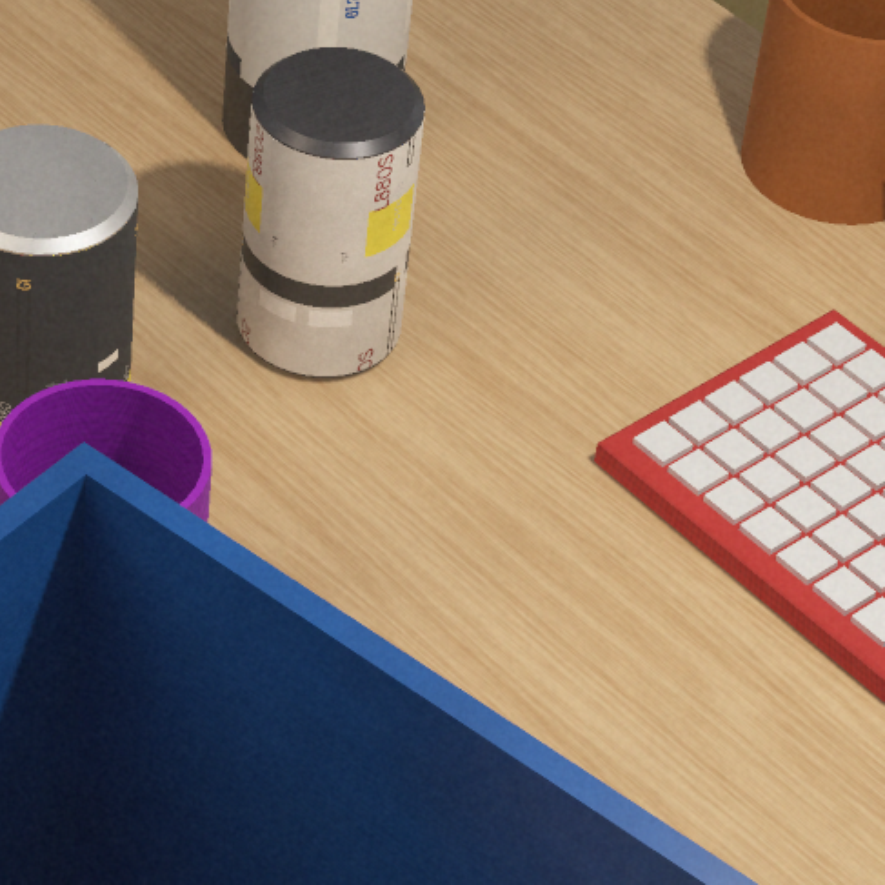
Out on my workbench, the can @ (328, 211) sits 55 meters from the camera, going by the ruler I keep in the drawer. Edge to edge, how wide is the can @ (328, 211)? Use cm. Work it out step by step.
55 meters can't be right, so I'll go by the picture.
Depth ≈ 139.8 cm
Opposite edges: (244, 206), (410, 218)
Size in pixels = sqrt((410 - 244)^2 + (218 - 206)^2) = 166 px
Focal length ≈ 3630 px
Real size = depth * size in pixels / focal length = 139.8 * 166 / 3630 = 6.4 cm
